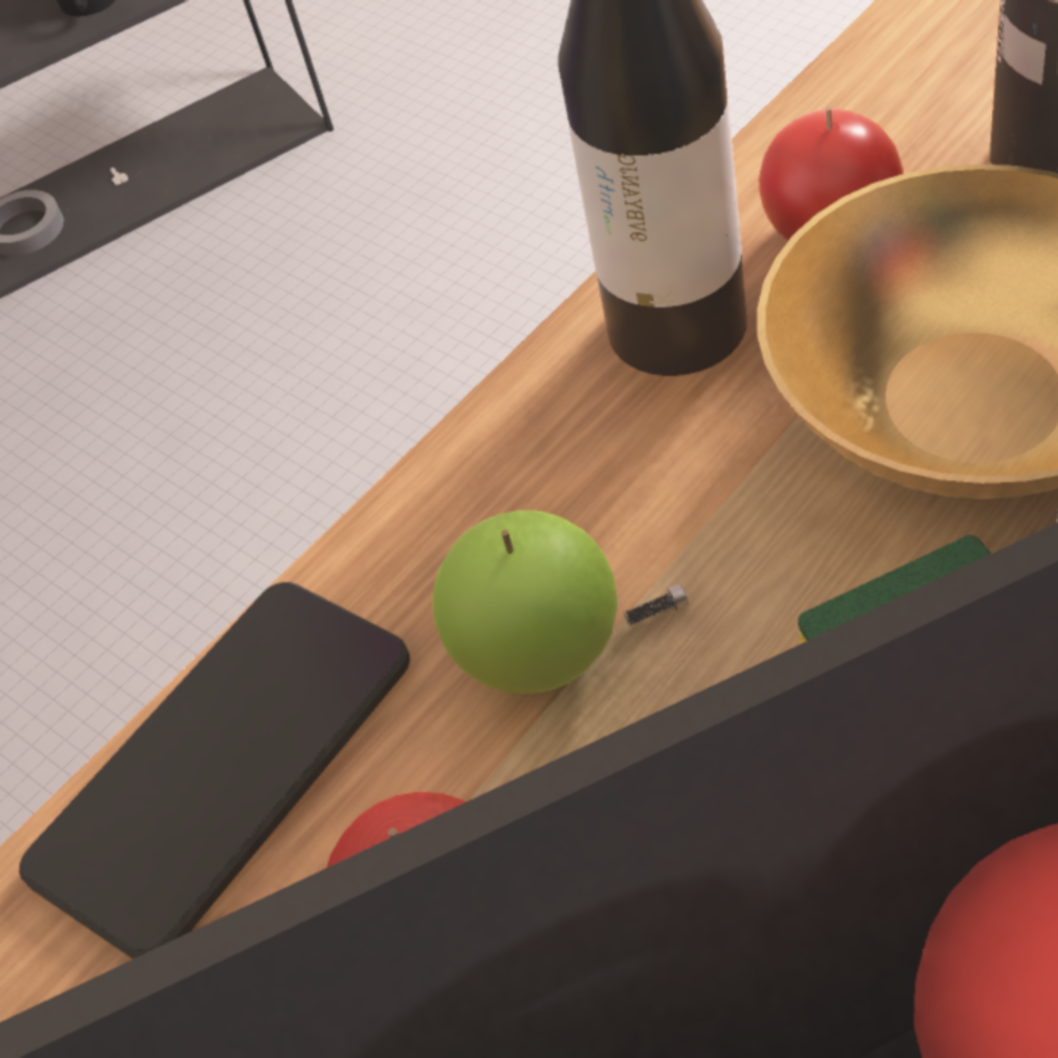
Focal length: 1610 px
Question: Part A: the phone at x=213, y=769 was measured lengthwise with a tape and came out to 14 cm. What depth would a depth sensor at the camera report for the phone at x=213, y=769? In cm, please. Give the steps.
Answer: Physical size ≈ 14.0 cm (your figure)
Opposite edges: (79, 921), (359, 616)
Apparent size = √((359 - 79)² + (921 - 616)²) = 414 px
Depth = focal length · physical size / apparent size = 1610 · 14.0 / 414 = 54.4 cm
